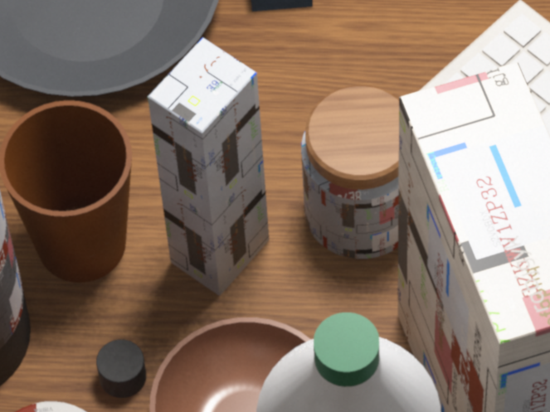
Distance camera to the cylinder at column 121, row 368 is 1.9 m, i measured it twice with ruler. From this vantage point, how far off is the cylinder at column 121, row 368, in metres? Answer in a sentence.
The cylinder at column 121, row 368 is at a depth of 1.9 m.
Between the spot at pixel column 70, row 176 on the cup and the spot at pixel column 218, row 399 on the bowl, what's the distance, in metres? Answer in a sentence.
Measured in 3D, the distance from the spot at pixel column 70, row 176 on the cup to the spot at pixel column 218, row 399 on the bowl is 0.18 m.
